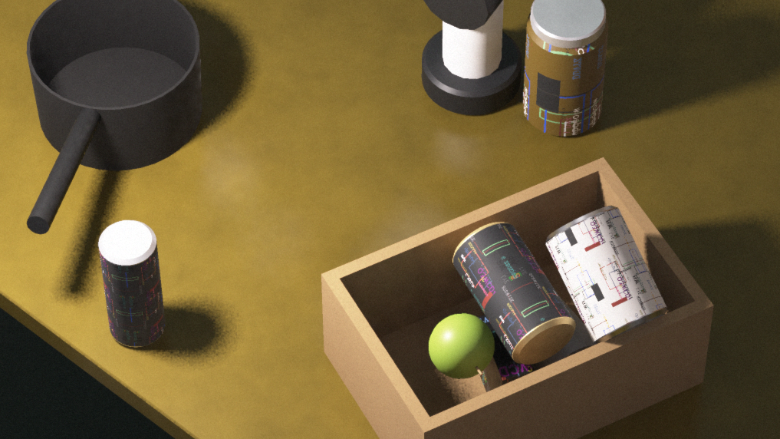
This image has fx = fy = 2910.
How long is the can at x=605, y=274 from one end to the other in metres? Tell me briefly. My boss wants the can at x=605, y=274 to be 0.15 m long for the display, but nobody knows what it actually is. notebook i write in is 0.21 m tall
Around 0.11 m, longest side.
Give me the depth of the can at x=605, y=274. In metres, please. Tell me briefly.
Depth: 2.62 m.
